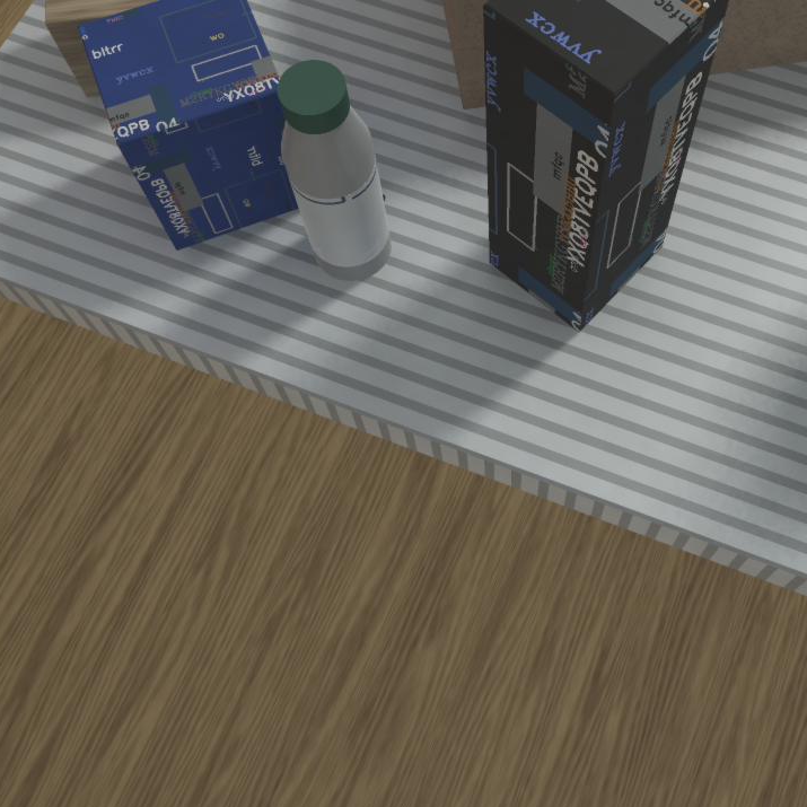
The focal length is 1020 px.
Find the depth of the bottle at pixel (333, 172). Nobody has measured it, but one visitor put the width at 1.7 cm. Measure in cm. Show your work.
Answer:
Actual size ≈ 4.1 cm
Endpoints: (290, 180), (374, 159)
Apparent size = √((374 - 290)² + (180 - 159)²) = 87 px
Depth = focal length · actual size / apparent size = 1020 · 4.1 / 87 = 48.1 cm
